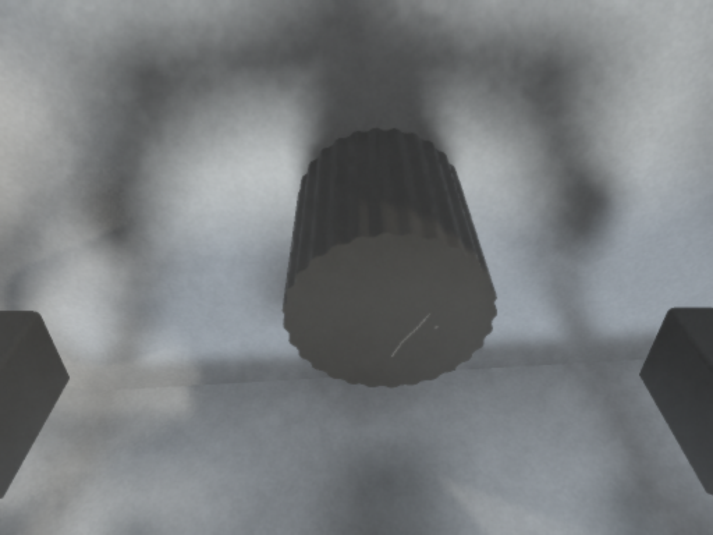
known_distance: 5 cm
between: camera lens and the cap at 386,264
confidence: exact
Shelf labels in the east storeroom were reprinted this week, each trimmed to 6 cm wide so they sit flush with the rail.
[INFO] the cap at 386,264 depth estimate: 5 cm
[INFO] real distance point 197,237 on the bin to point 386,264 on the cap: 4 cm
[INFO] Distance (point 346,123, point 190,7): 2 cm
